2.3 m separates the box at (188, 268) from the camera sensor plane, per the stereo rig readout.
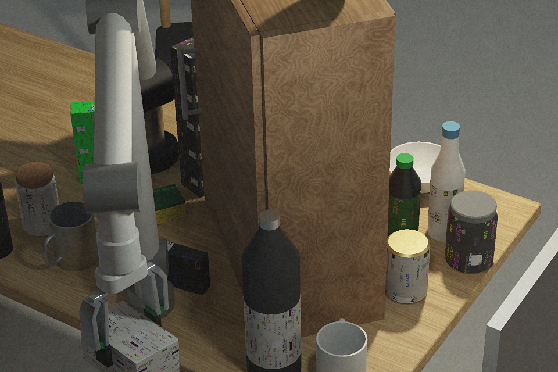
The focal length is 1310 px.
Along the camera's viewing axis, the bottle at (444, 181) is 2.35 m out.
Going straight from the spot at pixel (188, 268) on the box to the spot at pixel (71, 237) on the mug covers 0.22 m.
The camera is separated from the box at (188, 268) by 2.3 m.
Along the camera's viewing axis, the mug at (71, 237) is 2.34 m out.
